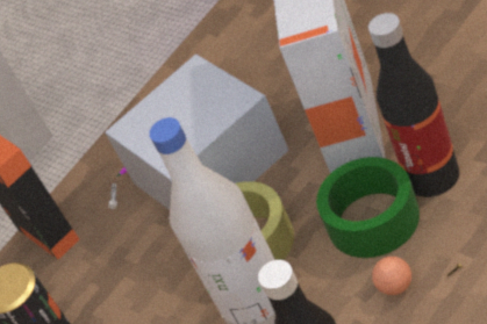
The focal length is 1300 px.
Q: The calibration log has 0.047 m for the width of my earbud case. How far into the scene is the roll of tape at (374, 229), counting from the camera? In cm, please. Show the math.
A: Actual span ≈ 9.8 cm
Opposite edges: (323, 222), (412, 192)
Apparent span = sqrt((412 - 323)^2 + (222 - 192)^2) = 94 px
Distance from the camera = focal length * actual span / apparent span = 1300 * 9.8 / 94 = 135.5 cm
